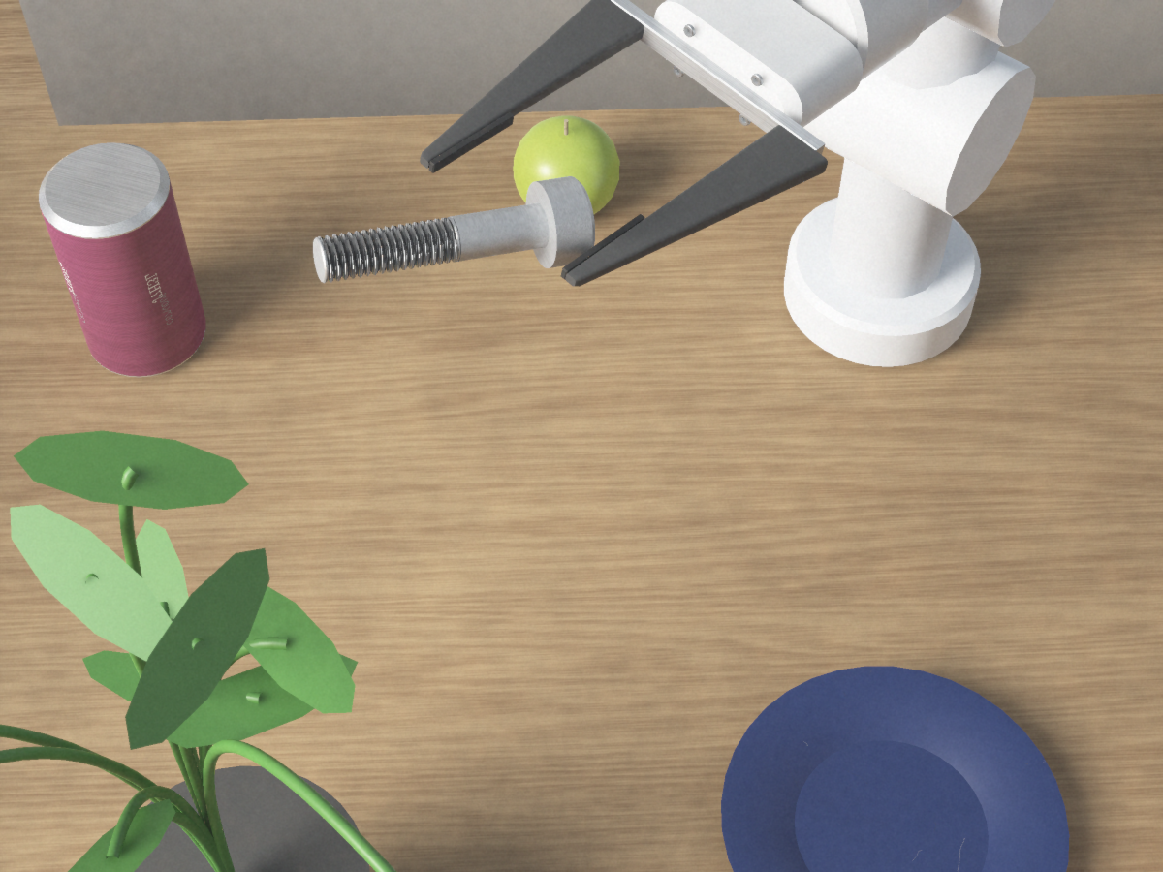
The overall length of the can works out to 13.1 cm.
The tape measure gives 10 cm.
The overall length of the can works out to 10 cm.
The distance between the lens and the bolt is 47.8 cm.
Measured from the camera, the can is 71.7 cm away.
